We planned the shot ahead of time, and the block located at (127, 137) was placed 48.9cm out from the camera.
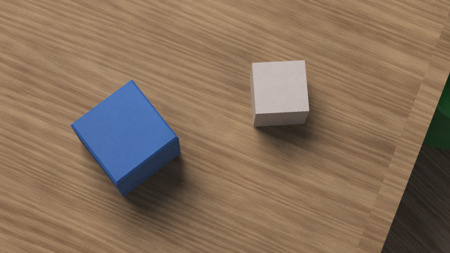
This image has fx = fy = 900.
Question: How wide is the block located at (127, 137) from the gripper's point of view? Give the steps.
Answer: Depth = 48.9 cm (given)
Edge pixels: (96, 161), (158, 113)
Span in pixels = √((158 - 96)² + (161 - 113)²) = 78 px
Actual span = depth × span in pixels / focal length = 48.9 × 78 / 900 = 4.2 cm
